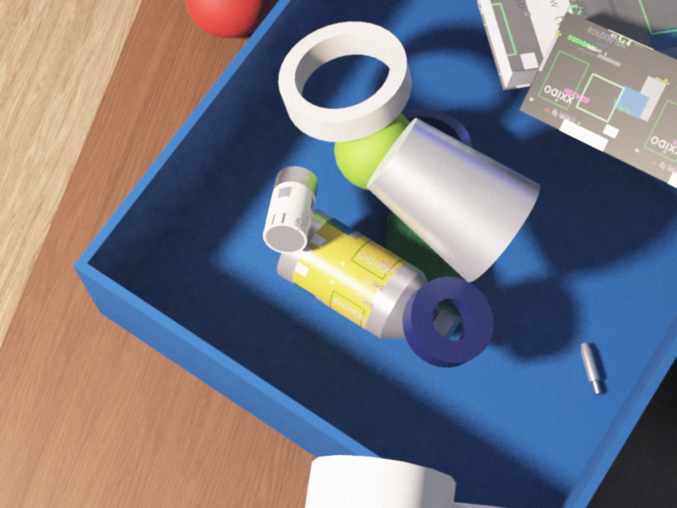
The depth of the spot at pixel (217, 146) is 107.3 cm.
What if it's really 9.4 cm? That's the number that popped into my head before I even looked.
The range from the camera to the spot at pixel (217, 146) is 107.3 cm.
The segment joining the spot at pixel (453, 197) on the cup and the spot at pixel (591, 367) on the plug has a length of 20.9 cm.
